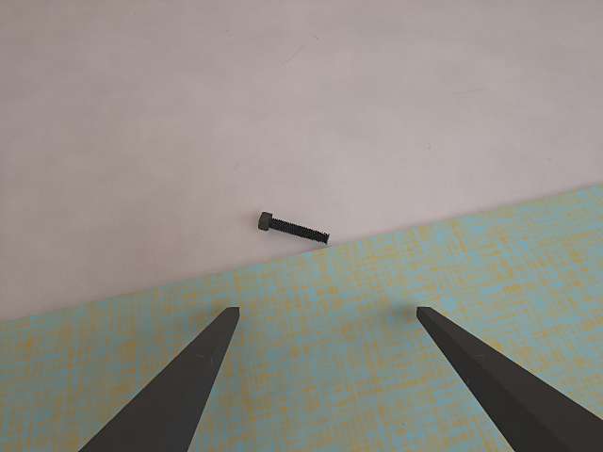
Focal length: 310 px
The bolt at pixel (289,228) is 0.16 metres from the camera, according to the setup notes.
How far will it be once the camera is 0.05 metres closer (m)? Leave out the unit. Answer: 0.11
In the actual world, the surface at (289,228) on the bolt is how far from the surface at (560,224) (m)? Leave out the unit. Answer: 0.15
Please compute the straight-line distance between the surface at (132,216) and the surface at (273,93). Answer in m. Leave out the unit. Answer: 0.13
